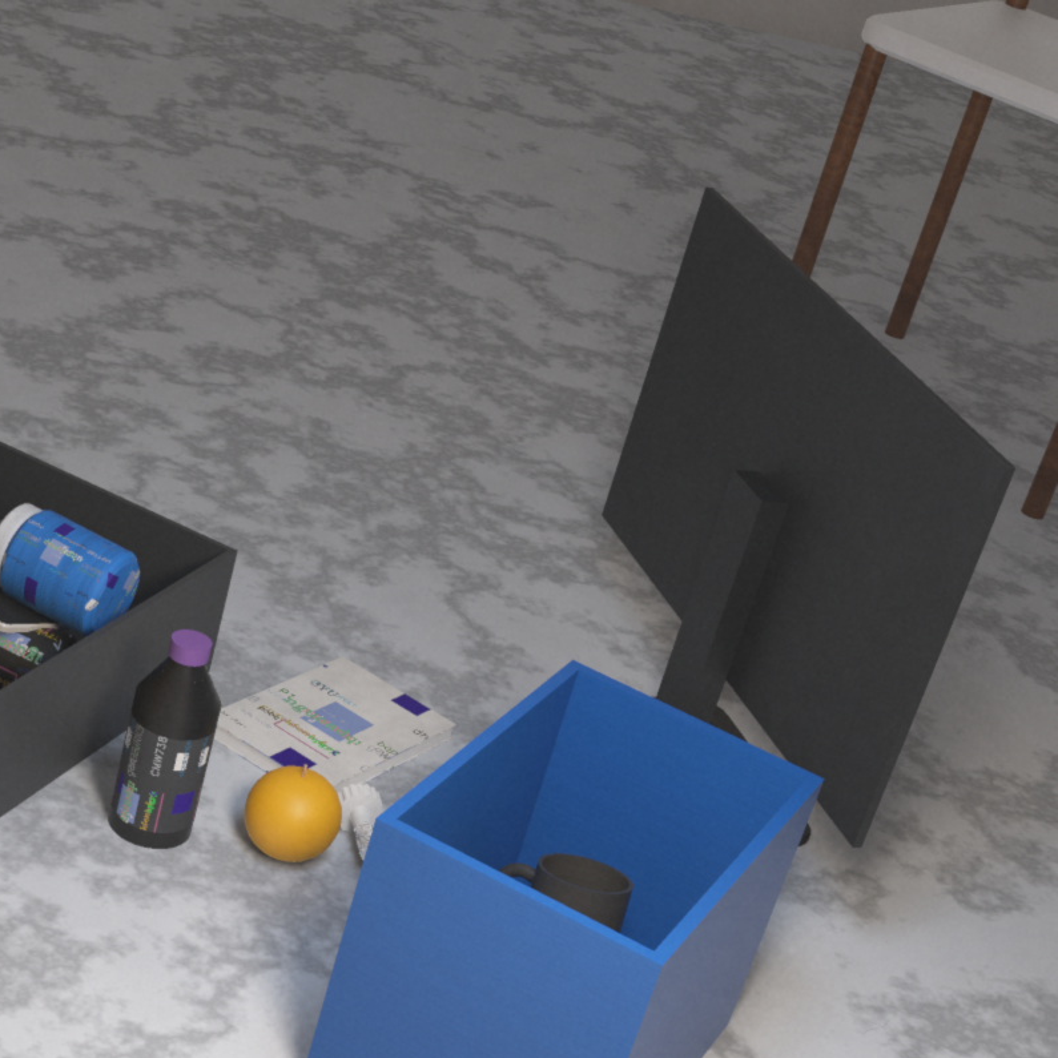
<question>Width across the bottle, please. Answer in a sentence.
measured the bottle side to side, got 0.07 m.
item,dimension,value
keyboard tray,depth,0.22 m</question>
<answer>The bottle has a width of 0.07 m.</answer>
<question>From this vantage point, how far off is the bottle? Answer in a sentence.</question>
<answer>The bottle has a depth from the camera of 1.91 m.</answer>
